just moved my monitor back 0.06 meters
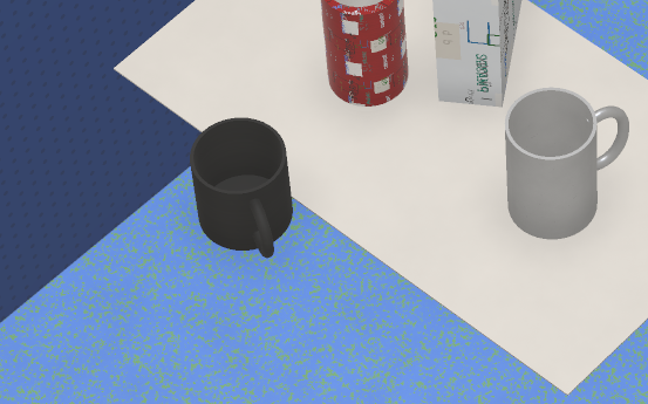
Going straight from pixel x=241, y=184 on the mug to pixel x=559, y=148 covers 0.27 meters.
